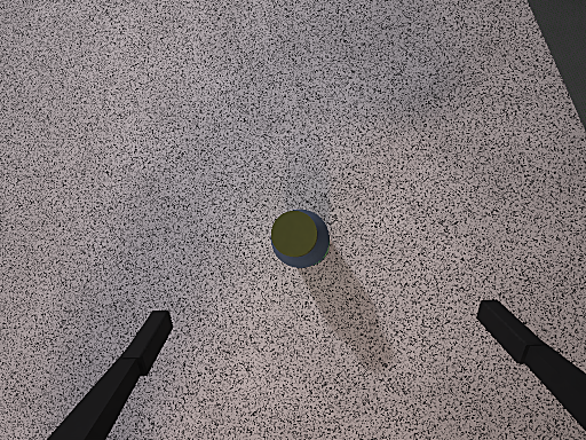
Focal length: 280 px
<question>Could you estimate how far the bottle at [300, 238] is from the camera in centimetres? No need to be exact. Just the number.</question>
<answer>18</answer>
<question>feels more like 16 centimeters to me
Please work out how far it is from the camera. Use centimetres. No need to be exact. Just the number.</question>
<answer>18</answer>
